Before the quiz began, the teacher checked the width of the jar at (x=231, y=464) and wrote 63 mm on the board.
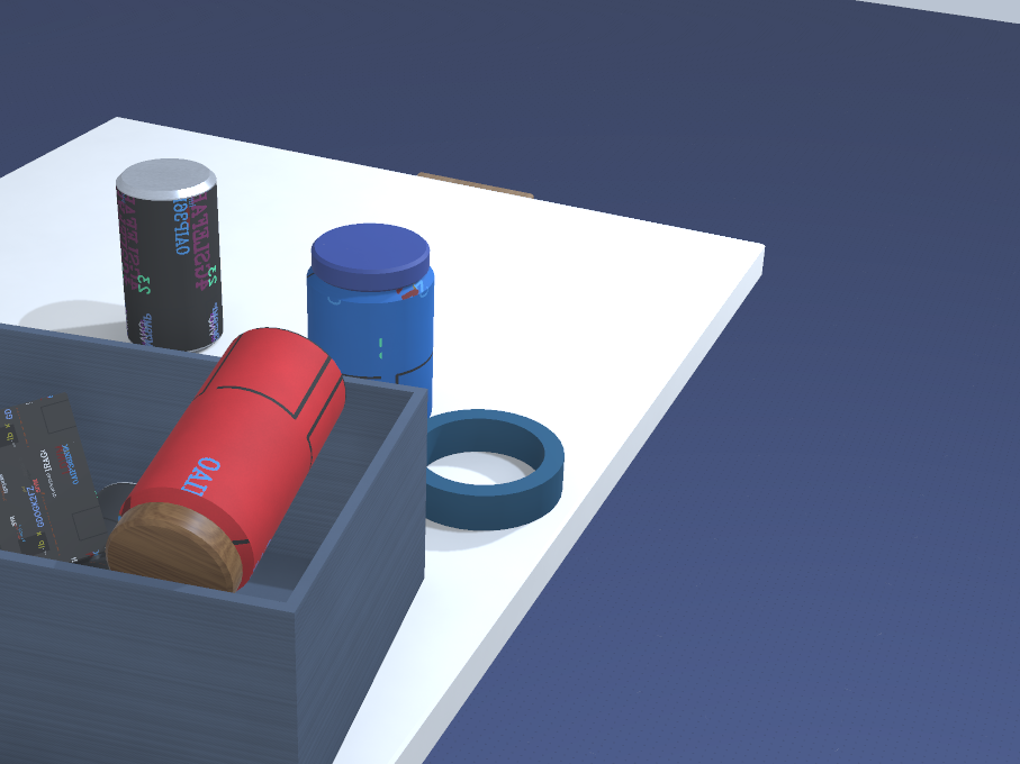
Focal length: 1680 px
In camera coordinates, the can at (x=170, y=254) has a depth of 1103 mm.
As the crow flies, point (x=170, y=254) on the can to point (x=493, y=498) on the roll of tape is 295 mm.
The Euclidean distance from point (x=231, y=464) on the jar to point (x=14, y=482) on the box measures 124 mm.
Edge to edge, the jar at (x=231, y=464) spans 63 mm.
